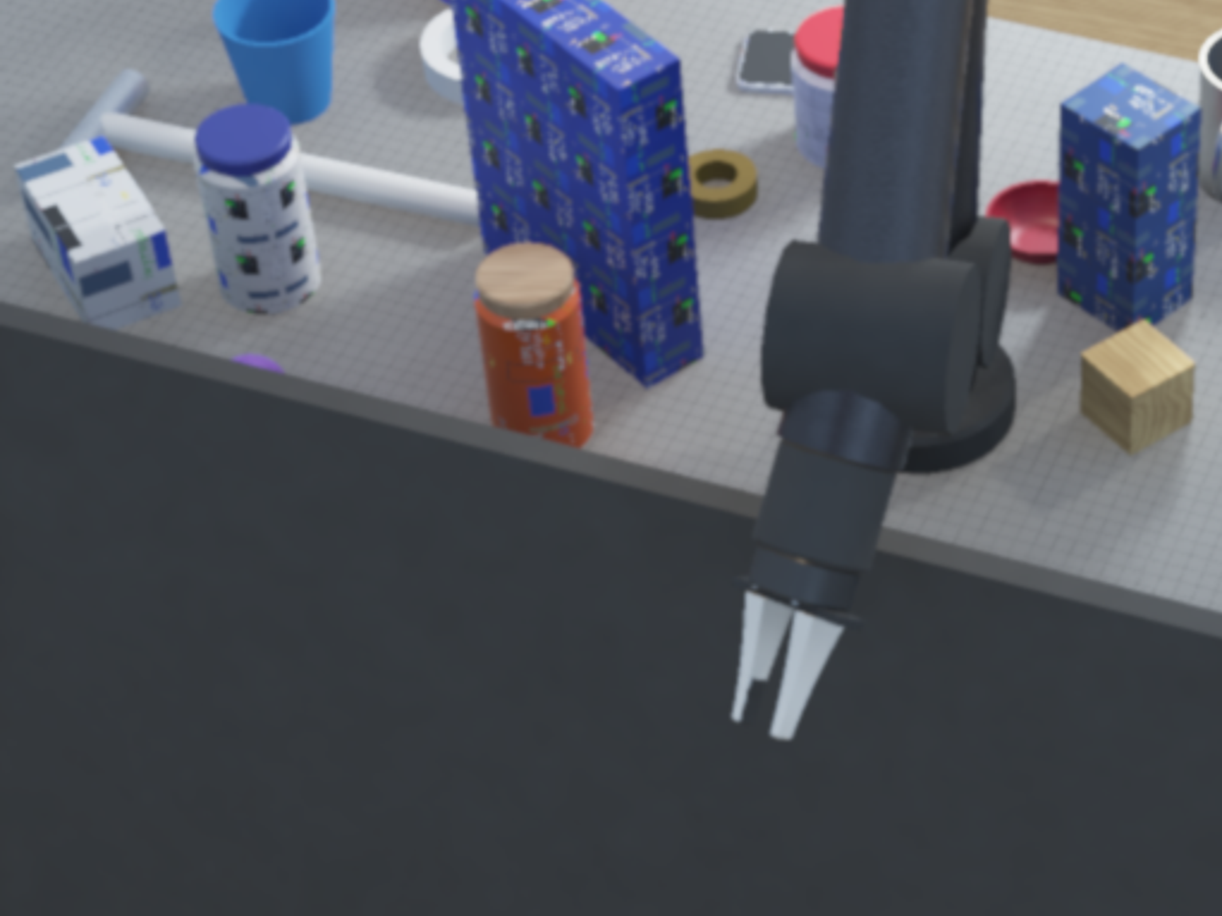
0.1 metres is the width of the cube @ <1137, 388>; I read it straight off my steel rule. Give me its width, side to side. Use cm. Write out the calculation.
Real size ~ 10.0 cm (given)
So the width is 10.0 cm.
